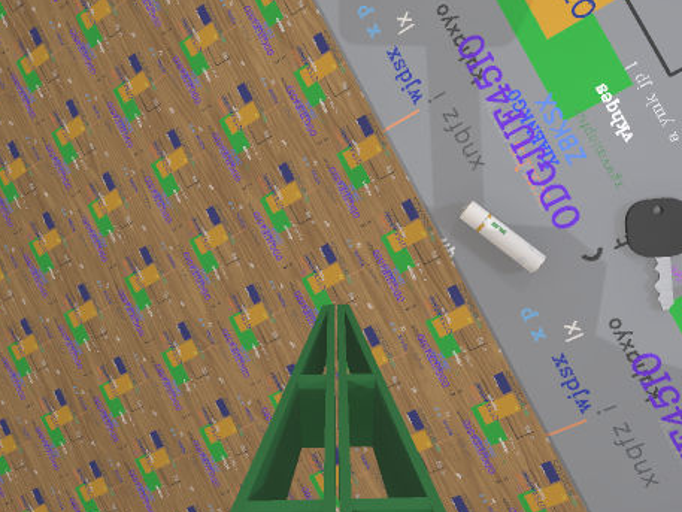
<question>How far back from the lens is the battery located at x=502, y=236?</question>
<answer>I'd say 23.6 cm.</answer>
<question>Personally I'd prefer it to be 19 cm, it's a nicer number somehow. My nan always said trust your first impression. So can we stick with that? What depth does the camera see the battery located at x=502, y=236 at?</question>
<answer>Maybe 23.6 cm.</answer>
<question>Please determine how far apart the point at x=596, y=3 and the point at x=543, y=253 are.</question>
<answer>Somewhere around 11.9 cm.</answer>
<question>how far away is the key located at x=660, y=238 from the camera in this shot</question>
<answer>Approximately 22.7 cm.</answer>
